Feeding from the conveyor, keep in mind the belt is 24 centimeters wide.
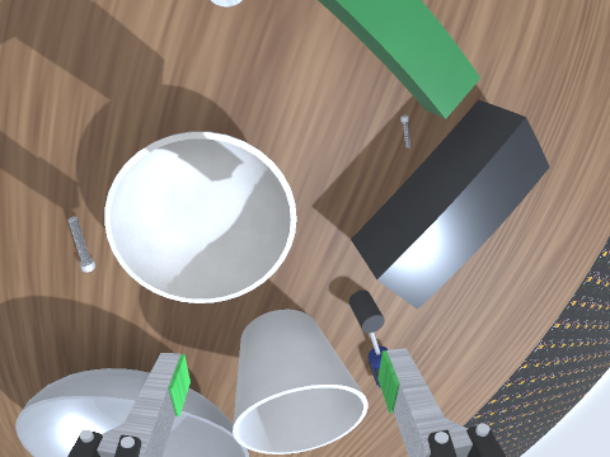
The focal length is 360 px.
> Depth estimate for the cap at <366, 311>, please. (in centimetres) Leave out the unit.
24
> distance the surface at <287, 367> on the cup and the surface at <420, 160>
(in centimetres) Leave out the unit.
15
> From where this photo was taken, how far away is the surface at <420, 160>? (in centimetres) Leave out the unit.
21
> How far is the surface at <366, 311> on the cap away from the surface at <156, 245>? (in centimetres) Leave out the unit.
14
